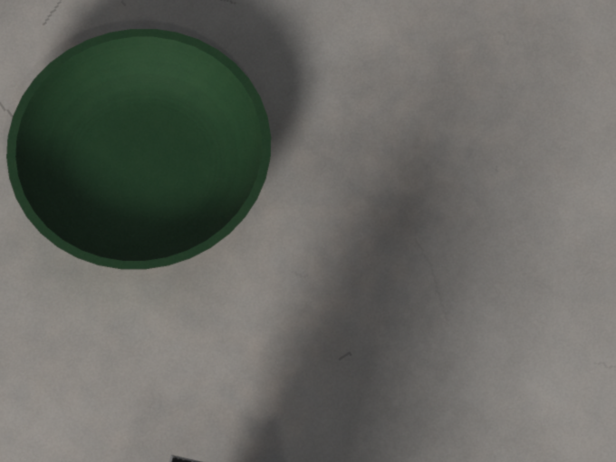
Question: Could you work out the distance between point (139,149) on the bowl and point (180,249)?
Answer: About 0.04 metres, straight-line.

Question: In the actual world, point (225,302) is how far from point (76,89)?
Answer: roughly 0.09 metres

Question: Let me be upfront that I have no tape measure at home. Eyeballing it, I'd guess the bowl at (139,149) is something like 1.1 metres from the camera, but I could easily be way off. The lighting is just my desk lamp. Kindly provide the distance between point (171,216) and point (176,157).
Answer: Roughly 0.02 metres in a straight line.

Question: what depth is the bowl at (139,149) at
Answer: Close to 1.08 metres.

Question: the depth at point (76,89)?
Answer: 1.08 metres from the camera.

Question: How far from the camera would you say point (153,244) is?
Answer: That's 1.06 metres.

